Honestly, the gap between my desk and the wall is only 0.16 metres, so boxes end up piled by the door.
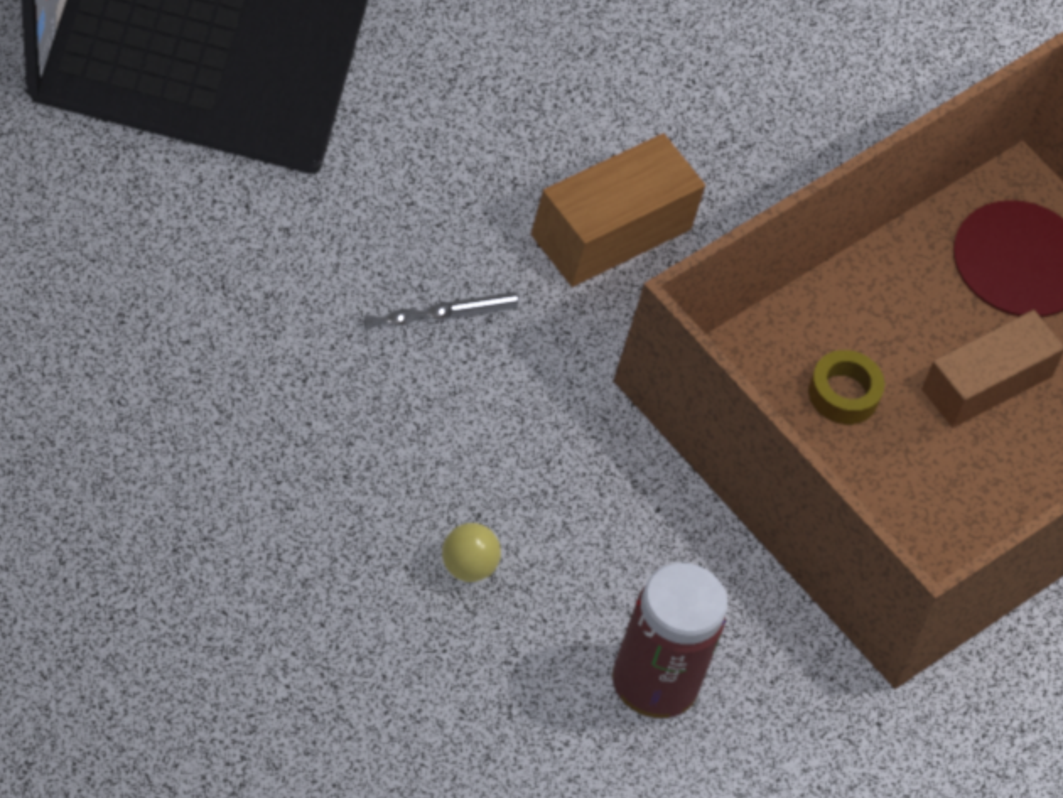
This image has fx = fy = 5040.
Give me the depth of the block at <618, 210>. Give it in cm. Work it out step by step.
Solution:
True size ≈ 12.1 cm
Opposite edges: (540, 247), (695, 172)
Size in the image = √((695 − 540)² + (247 − 172)²) = 172 px
Distance = focal length × true size / size in the image = 5040 × 12.1 / 172 = 354.6 cm
